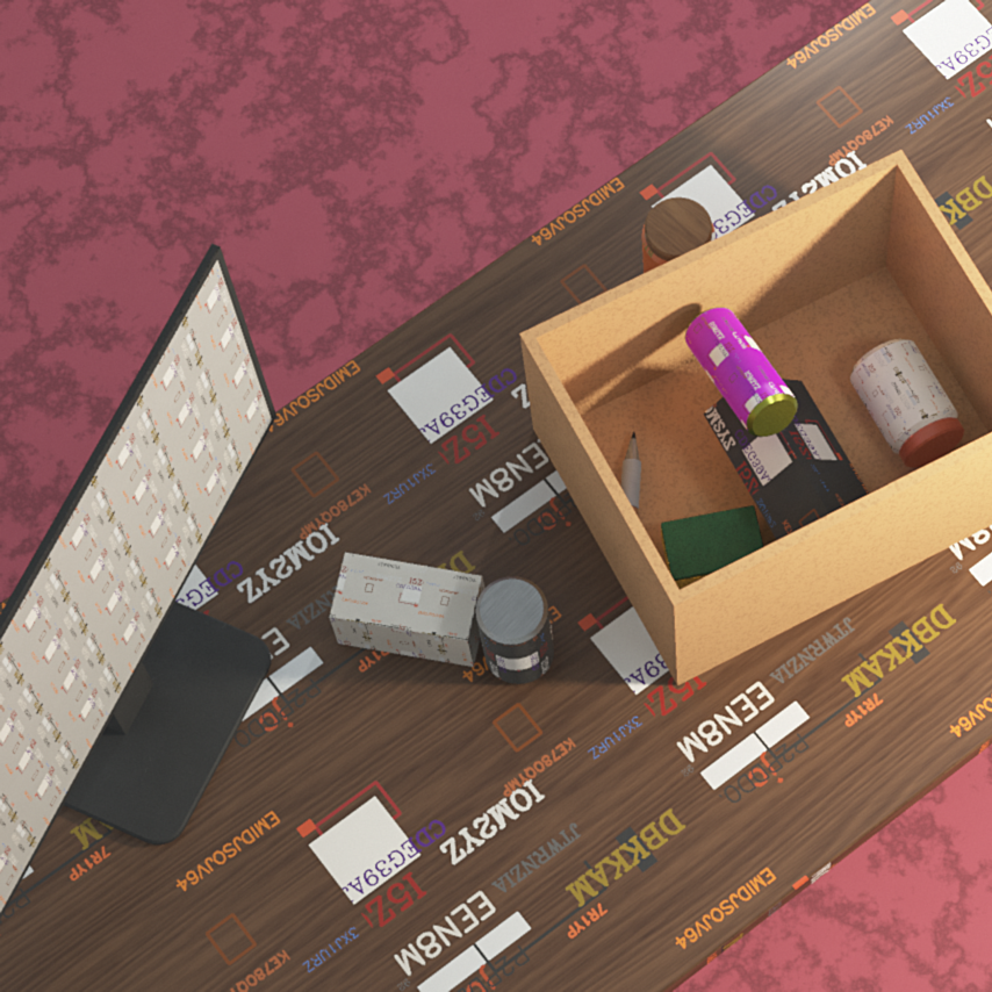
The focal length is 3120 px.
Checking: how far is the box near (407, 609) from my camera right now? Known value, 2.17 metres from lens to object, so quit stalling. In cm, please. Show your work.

Depth = 217.0 cm (from the question)
No estimate is needed, so the answer is 217.0 cm.
